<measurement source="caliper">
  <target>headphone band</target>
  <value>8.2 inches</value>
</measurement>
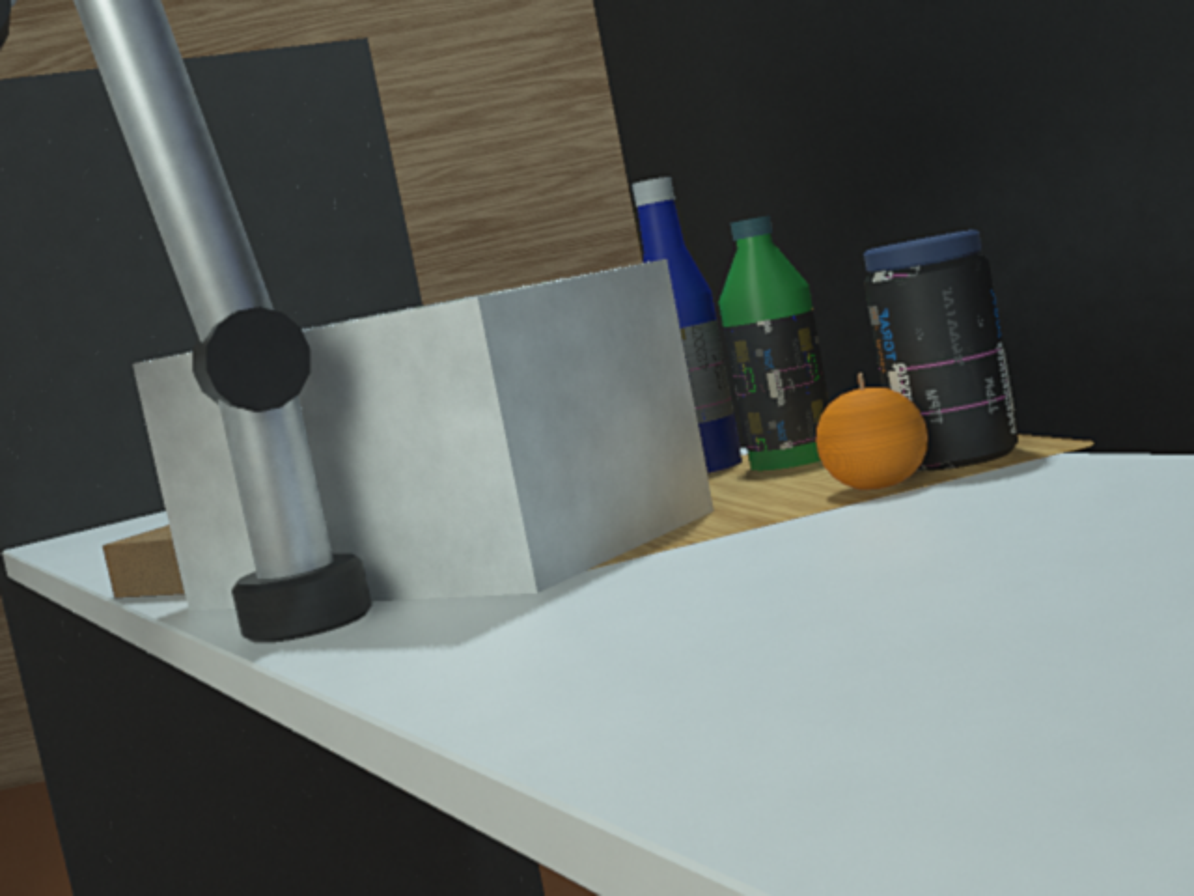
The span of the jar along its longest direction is 5.9 inches.
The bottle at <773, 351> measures 2.6 inches across.
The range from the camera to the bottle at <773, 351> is 46.8 inches.
